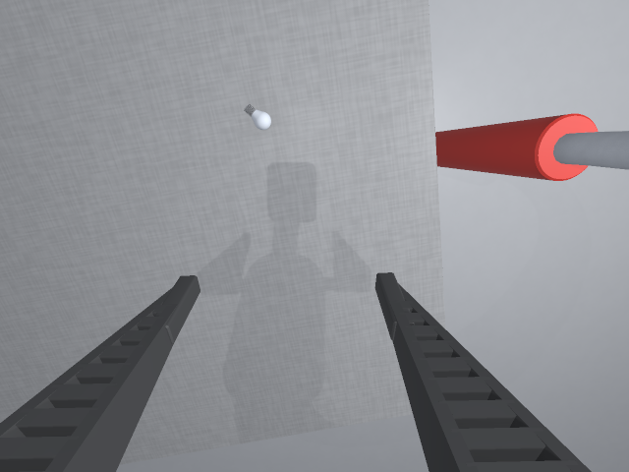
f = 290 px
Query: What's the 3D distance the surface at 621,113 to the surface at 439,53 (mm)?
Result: 817 mm.
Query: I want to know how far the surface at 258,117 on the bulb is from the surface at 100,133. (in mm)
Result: 218 mm.
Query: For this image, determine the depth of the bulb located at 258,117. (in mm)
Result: 371 mm.
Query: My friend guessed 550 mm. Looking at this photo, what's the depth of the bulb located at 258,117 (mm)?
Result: 371 mm.
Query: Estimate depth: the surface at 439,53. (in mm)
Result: 1103 mm.
